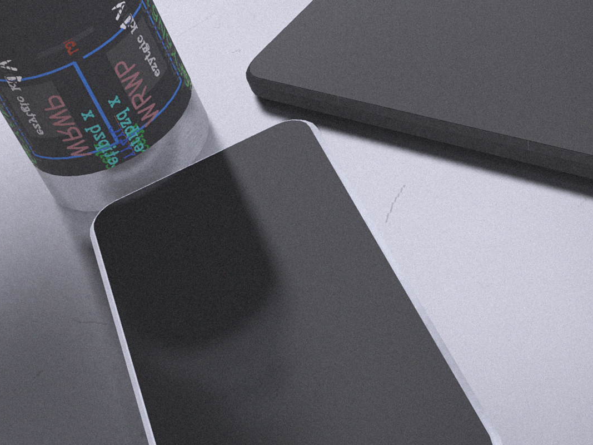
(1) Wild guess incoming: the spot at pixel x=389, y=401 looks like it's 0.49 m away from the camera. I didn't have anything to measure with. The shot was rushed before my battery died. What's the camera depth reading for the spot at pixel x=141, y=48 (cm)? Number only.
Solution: 38.2
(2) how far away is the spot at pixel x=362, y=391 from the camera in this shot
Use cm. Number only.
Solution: 30.4
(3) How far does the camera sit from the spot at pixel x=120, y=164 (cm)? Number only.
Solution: 39.3
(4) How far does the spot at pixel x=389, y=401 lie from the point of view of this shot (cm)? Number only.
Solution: 29.9
